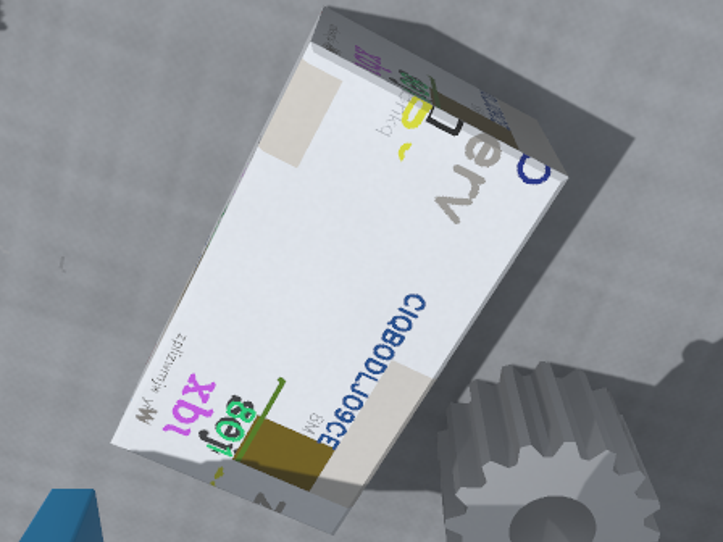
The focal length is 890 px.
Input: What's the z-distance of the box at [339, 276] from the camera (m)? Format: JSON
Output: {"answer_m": 0.114}
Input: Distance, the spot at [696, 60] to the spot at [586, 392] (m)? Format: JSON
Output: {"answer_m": 0.054}
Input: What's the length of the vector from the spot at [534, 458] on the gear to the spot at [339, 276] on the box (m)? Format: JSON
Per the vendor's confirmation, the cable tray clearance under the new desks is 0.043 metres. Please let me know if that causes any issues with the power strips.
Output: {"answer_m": 0.043}
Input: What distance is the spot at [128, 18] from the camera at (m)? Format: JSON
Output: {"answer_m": 0.126}
